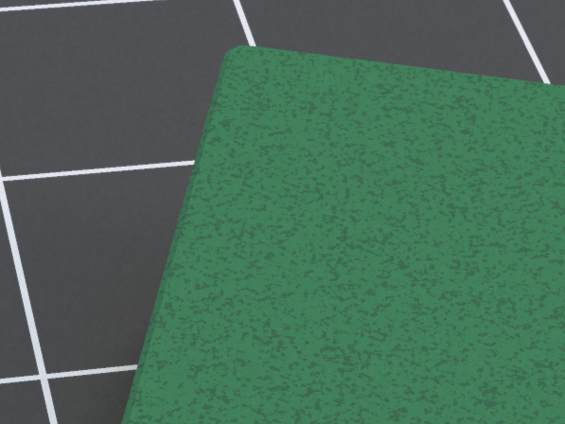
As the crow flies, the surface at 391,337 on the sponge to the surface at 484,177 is 38 millimetres.
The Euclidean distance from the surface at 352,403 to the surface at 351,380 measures 4 millimetres.
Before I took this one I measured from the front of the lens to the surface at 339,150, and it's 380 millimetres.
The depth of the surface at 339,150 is 380 millimetres.
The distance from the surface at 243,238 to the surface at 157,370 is 29 millimetres.
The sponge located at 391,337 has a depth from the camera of 349 millimetres.
